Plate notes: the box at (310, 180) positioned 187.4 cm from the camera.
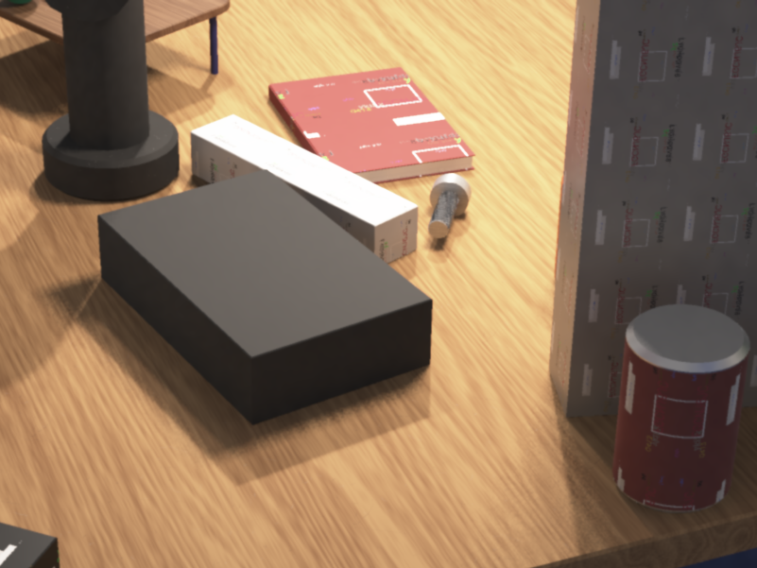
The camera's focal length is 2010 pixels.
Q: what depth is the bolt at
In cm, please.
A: 188.6 cm.
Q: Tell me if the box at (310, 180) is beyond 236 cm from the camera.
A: no
